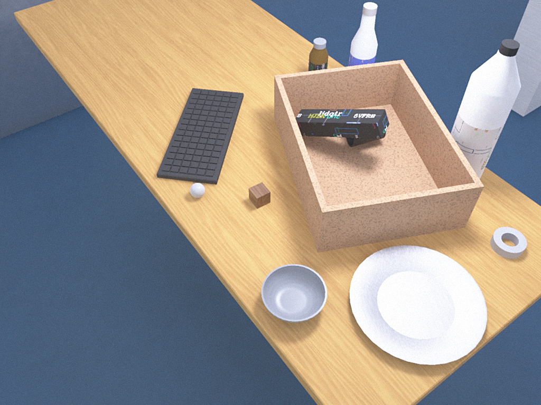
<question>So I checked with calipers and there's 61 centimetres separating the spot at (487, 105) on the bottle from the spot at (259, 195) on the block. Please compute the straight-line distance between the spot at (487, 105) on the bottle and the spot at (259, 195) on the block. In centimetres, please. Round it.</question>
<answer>No need to estimate: it's 61 centimetres.</answer>
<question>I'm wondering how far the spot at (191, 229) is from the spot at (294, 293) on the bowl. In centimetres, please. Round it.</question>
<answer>I get 33 centimetres.</answer>
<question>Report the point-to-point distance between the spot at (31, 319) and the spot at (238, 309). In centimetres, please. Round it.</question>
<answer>It comes to 87 centimetres.</answer>
